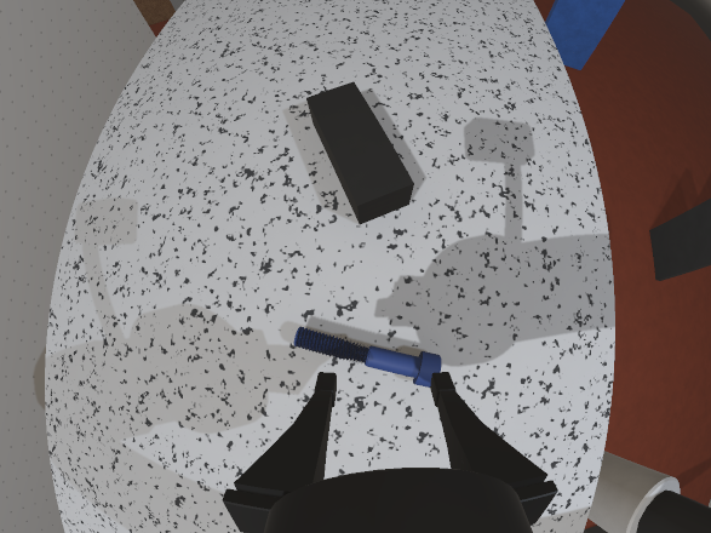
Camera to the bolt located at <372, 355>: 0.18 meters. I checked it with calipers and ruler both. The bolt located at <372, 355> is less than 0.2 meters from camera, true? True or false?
true

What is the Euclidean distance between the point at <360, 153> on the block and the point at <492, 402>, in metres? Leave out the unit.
0.184

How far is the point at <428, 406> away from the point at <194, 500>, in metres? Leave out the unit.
0.193

